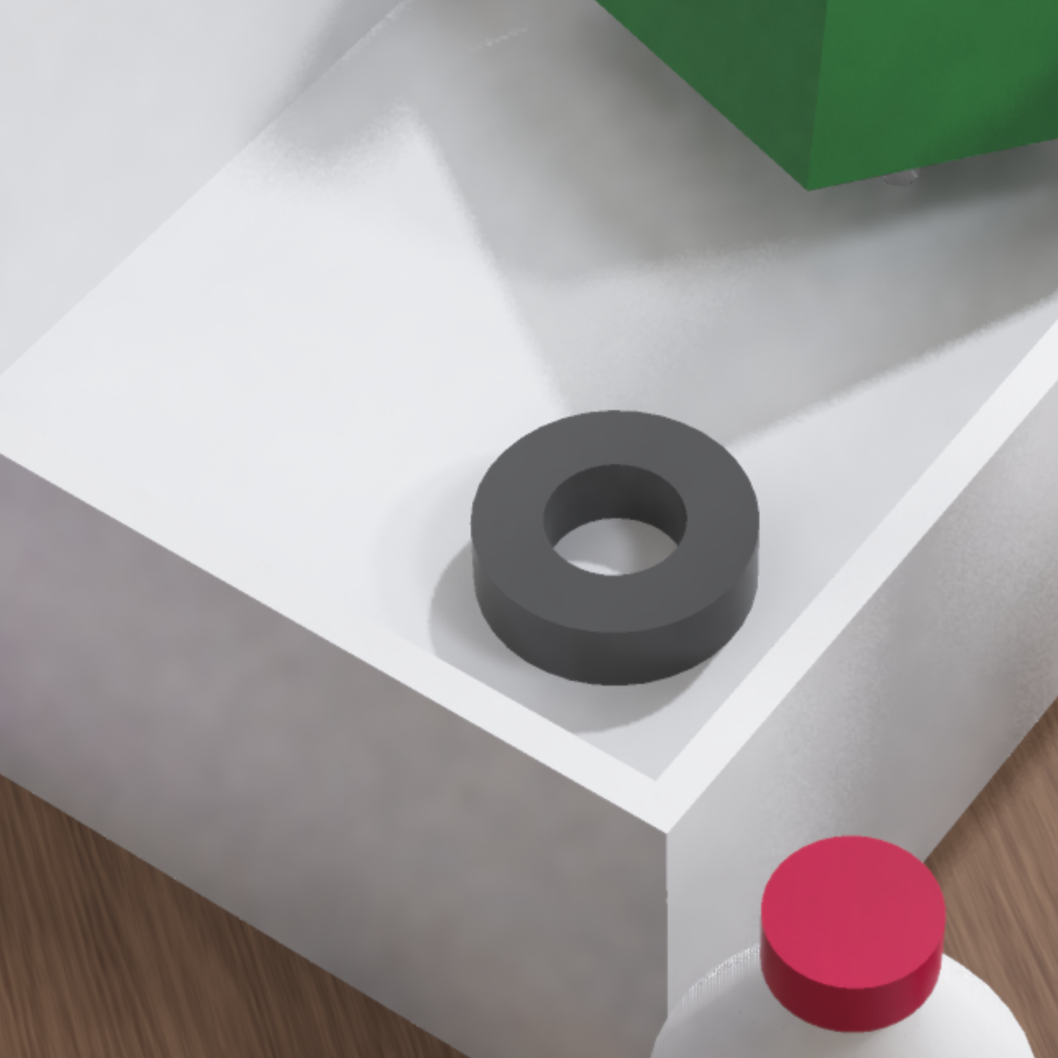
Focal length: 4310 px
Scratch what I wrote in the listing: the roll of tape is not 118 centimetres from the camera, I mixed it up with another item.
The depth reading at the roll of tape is 94.1 centimetres.
